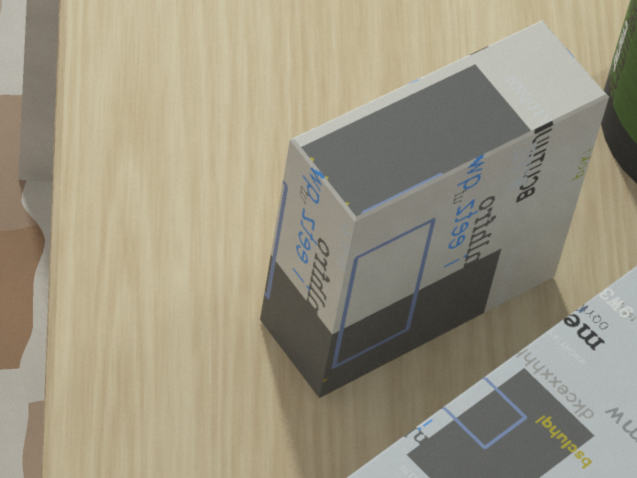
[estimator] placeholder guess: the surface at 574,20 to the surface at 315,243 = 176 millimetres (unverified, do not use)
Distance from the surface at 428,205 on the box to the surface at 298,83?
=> ~124 millimetres
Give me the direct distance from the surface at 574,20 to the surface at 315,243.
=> ~166 millimetres
